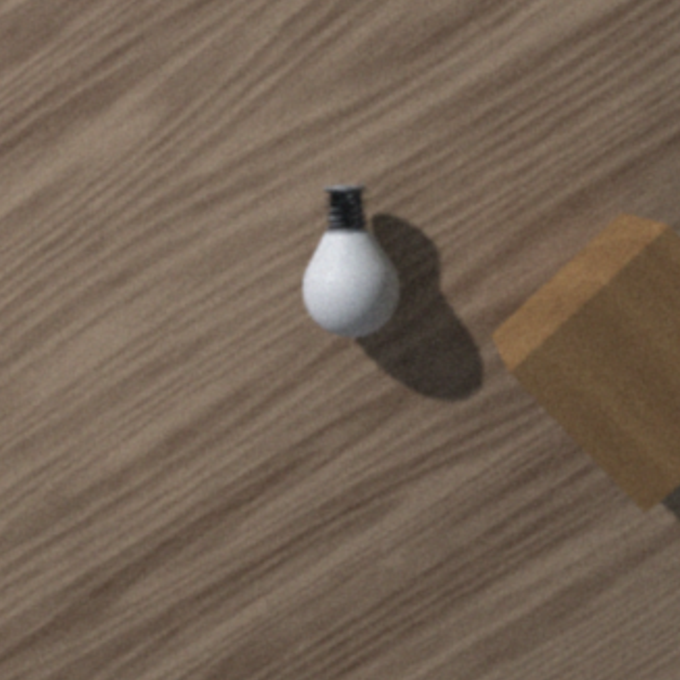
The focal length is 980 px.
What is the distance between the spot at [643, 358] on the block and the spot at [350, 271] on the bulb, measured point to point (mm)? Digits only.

76

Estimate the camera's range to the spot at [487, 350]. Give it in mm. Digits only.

278

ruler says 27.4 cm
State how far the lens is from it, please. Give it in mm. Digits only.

274

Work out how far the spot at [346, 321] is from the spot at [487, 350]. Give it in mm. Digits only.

46

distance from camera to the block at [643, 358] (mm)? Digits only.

223

